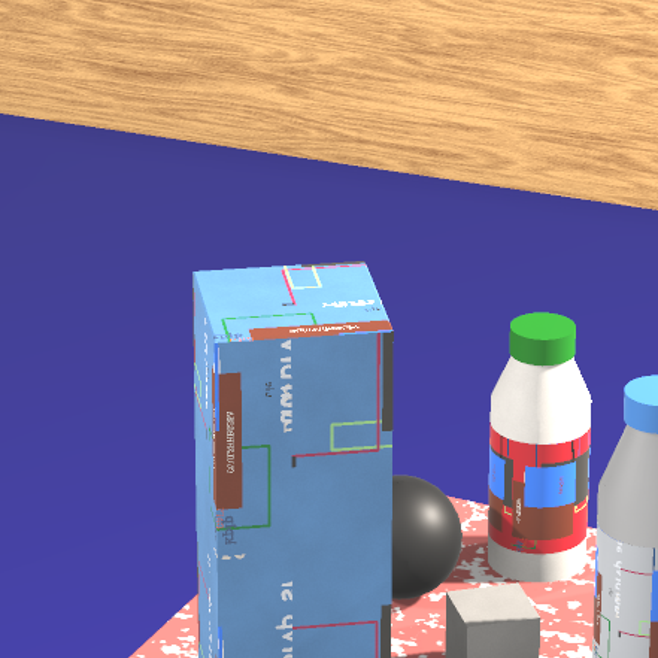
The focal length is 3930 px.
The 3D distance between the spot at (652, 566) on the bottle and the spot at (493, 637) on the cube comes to 0.09 meters.
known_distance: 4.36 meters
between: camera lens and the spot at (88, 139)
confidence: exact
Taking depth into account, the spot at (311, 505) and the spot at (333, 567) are 0.03 meters apart.
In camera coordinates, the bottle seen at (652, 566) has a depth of 1.66 meters.
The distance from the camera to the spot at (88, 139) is 4.36 meters.
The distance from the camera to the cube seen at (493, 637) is 1.71 meters.
